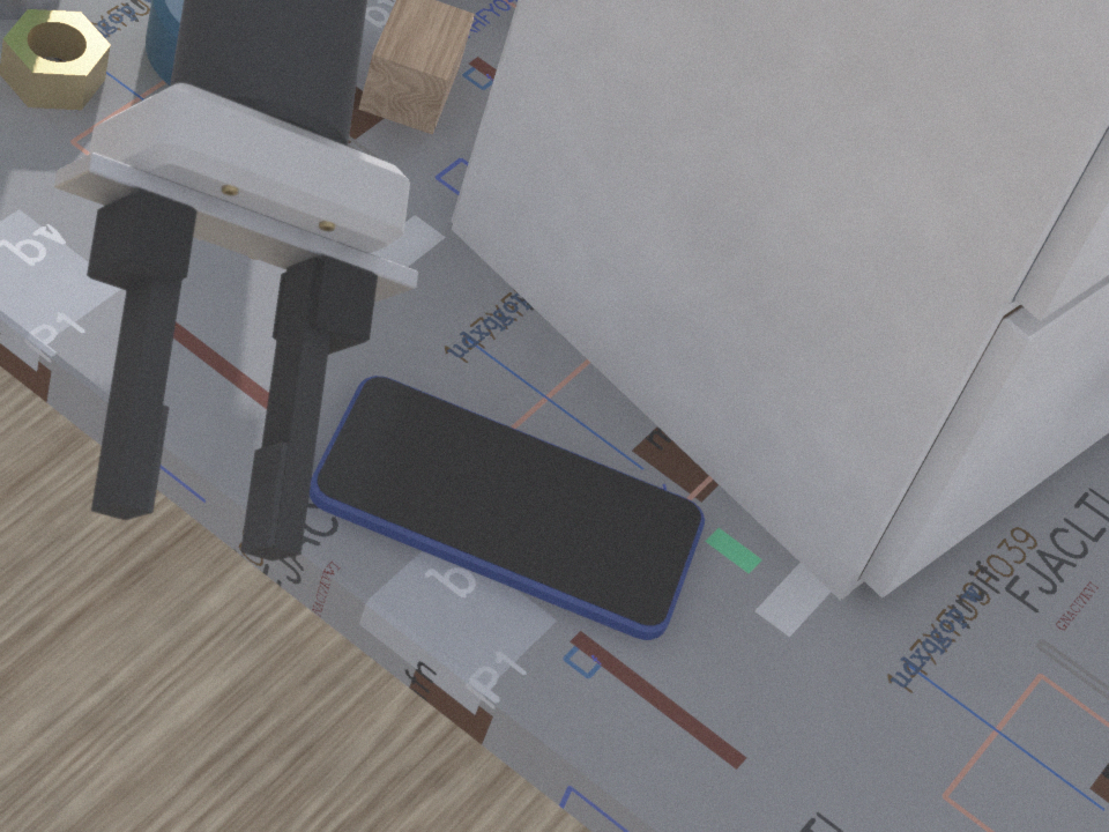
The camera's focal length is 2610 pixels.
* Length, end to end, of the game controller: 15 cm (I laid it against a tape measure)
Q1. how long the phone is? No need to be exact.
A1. 15 cm.

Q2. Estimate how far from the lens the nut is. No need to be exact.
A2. 111 cm.

